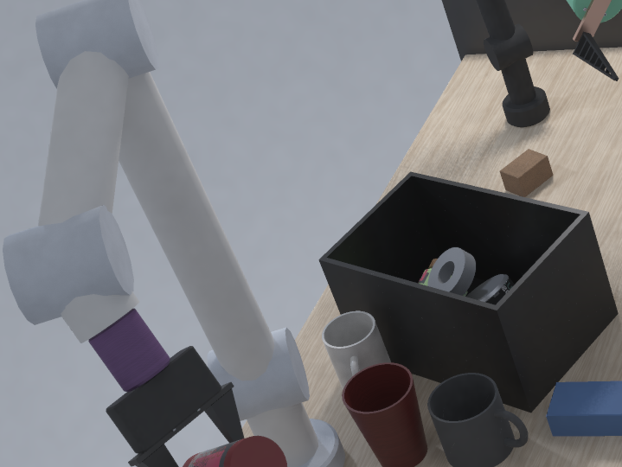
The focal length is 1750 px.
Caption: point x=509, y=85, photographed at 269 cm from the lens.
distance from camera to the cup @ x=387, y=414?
211 cm
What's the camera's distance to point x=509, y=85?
269 cm
